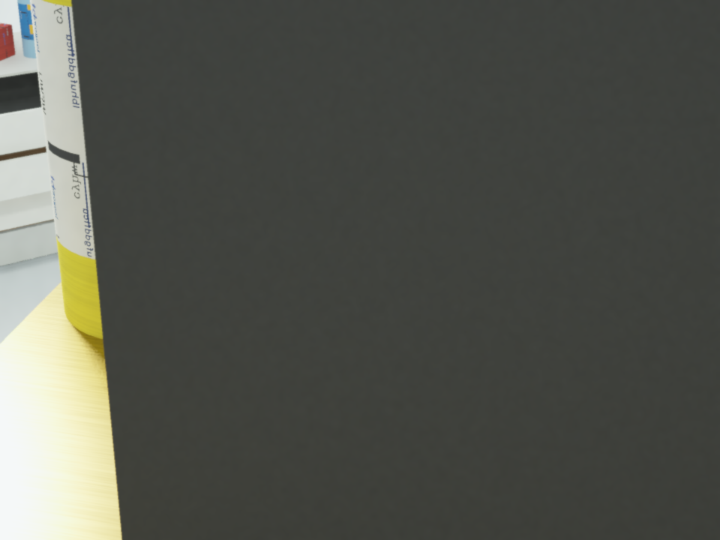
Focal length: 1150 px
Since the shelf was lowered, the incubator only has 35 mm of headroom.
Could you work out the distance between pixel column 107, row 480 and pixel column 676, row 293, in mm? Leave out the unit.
229
